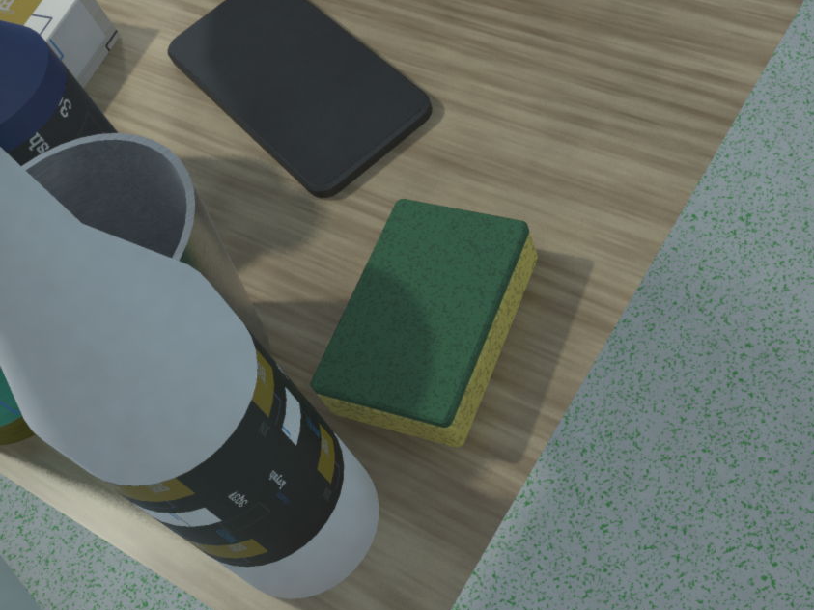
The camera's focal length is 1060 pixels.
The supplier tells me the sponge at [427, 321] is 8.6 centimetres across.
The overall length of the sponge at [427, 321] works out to 12.9 centimetres.
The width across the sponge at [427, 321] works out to 8.6 centimetres.
